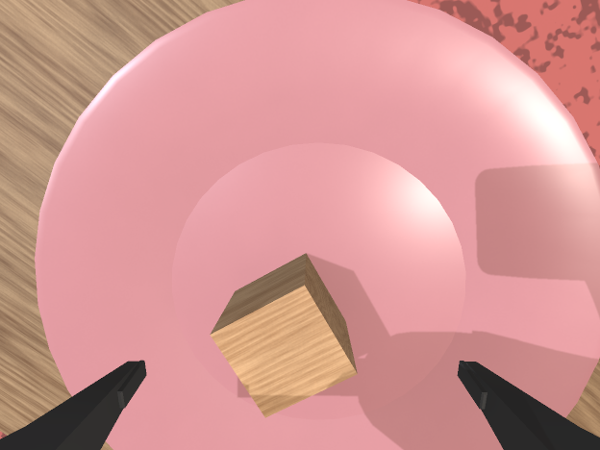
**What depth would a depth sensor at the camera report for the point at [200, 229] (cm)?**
around 14.1 cm

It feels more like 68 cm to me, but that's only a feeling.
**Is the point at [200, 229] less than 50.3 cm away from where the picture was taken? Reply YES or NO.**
YES

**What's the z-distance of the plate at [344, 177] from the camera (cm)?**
around 13.5 cm

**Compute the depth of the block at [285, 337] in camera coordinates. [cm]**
around 10.9 cm

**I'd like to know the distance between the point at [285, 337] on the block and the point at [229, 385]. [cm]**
around 6.8 cm

